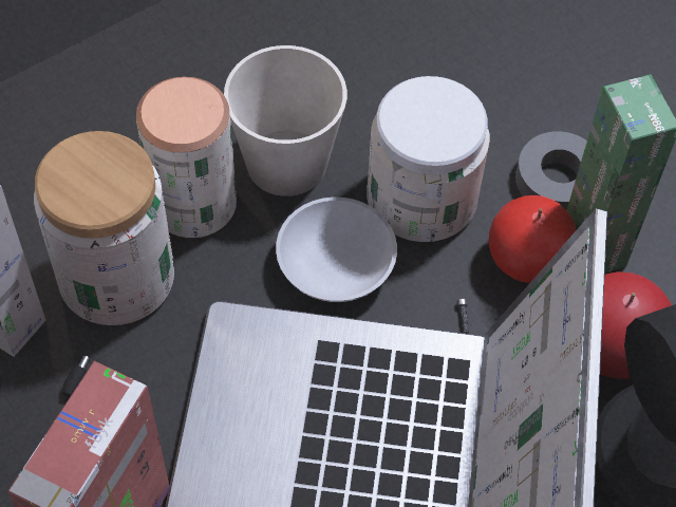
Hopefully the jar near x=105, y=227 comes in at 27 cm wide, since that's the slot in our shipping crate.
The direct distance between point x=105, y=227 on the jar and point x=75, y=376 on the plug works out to 13.4 cm.
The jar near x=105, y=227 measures 8.4 cm across.
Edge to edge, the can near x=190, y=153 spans 6 cm.
